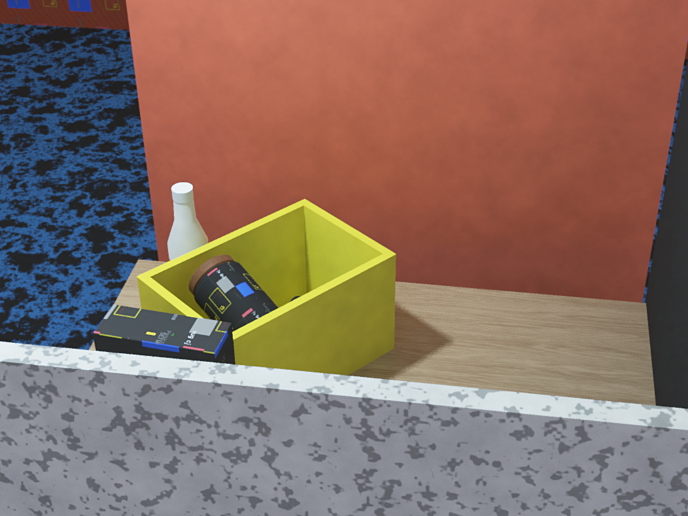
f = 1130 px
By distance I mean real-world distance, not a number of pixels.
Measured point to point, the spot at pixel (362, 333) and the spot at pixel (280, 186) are 39 centimetres apart.
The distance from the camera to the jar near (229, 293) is 151 centimetres.
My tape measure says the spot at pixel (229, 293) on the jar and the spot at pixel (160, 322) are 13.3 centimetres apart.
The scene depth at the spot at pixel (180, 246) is 156.7 centimetres.
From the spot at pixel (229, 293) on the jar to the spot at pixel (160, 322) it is 13.3 centimetres.
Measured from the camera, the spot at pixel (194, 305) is 154.8 centimetres away.
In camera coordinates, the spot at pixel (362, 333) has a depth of 153.3 centimetres.
